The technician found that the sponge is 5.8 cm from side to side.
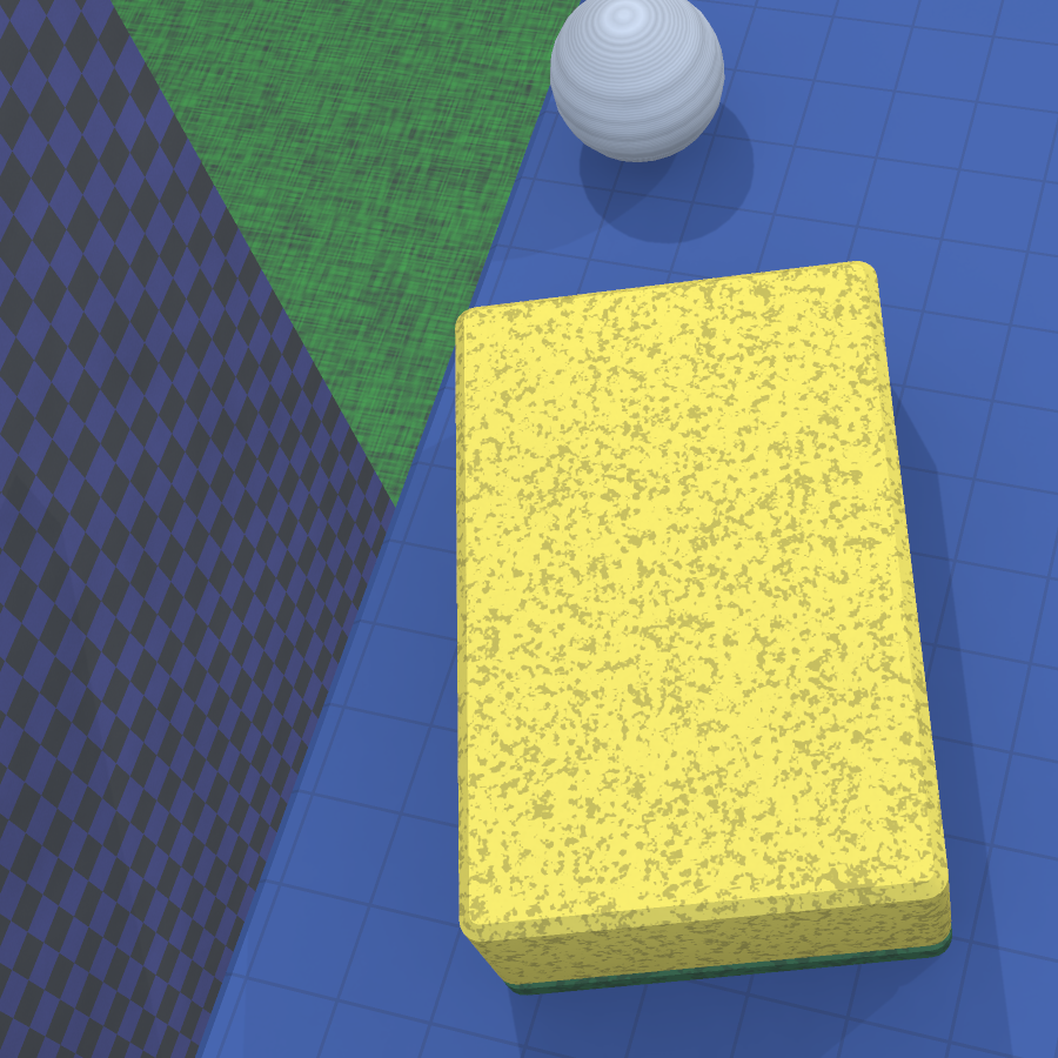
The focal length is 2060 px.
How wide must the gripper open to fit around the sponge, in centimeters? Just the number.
5.8
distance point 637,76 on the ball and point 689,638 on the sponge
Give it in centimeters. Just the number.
9.4
